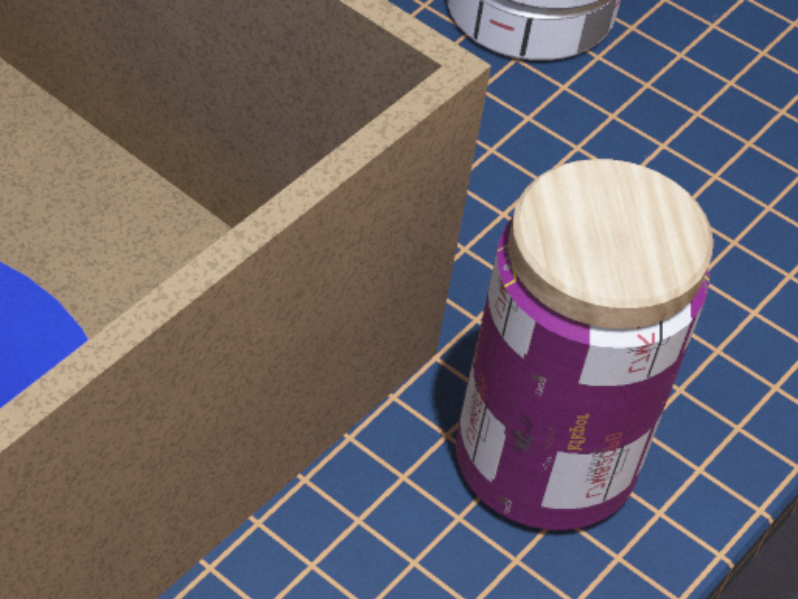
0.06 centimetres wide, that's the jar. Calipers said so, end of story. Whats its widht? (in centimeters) It looks closer to 7.3 centimetres, so I'd double-check that 0.06 centimetres.
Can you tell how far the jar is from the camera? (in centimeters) About 60.9 centimetres.
